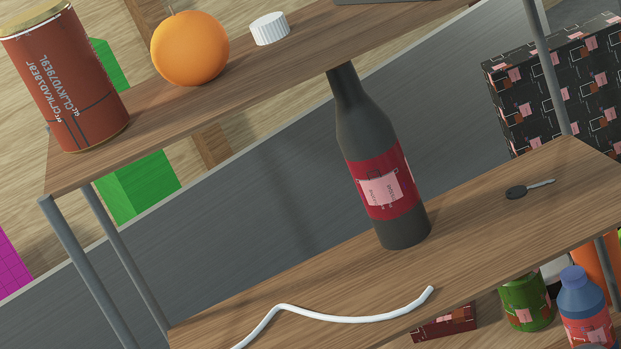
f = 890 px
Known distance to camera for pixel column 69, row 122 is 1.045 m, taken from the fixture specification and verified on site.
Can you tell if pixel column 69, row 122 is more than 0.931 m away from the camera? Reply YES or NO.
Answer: YES
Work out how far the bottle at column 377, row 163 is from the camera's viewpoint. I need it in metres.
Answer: 1.267 m
